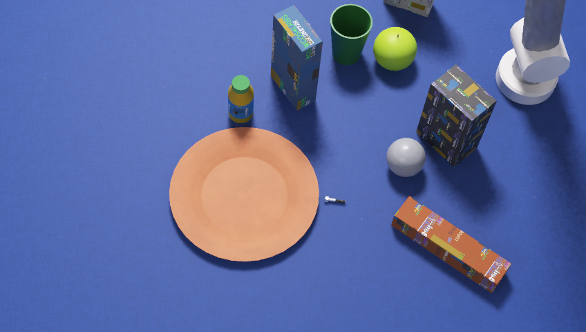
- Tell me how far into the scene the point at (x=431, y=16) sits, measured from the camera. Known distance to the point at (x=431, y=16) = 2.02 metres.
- The camera is 2.02 metres from the point at (x=431, y=16).
